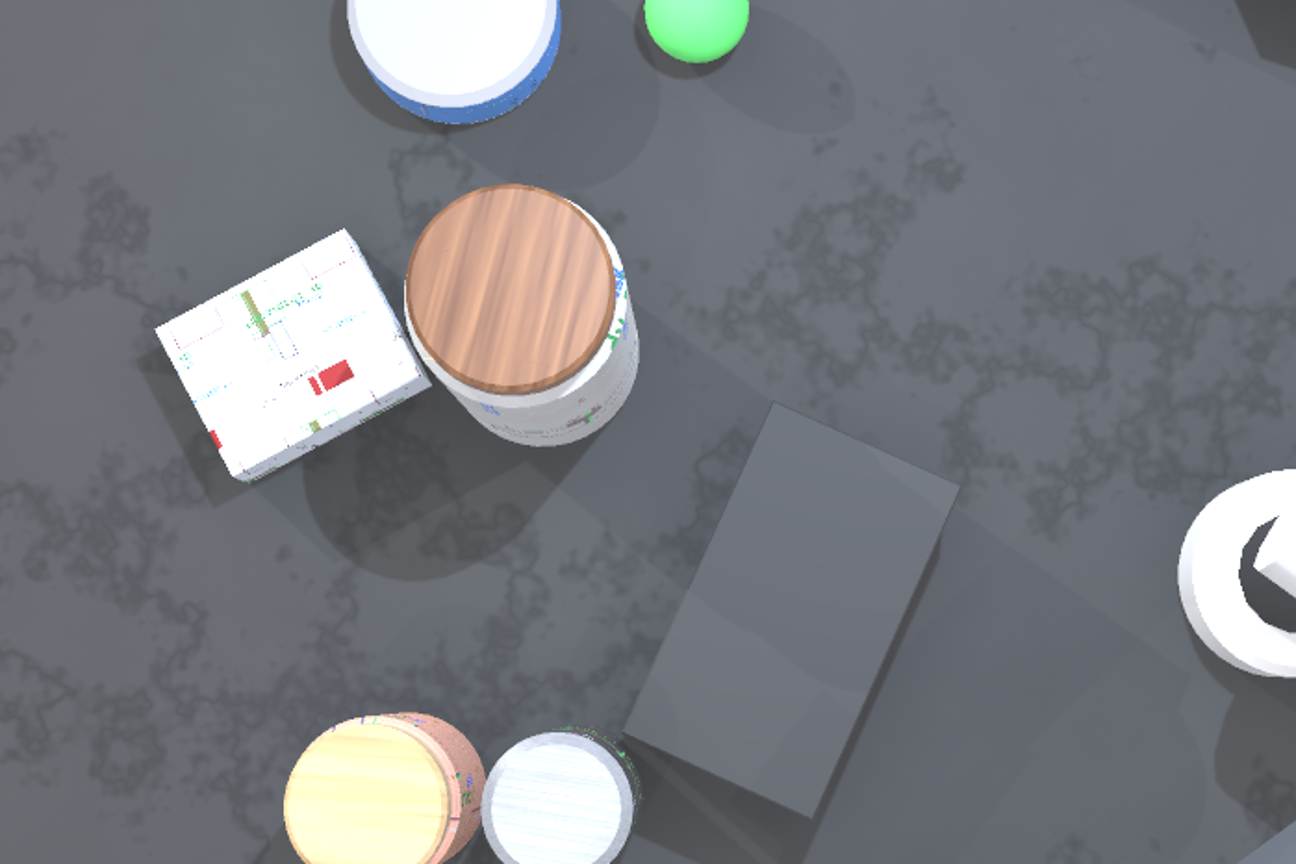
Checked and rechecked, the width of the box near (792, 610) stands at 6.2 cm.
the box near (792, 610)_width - 6.2 cm.
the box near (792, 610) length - 10.9 cm.
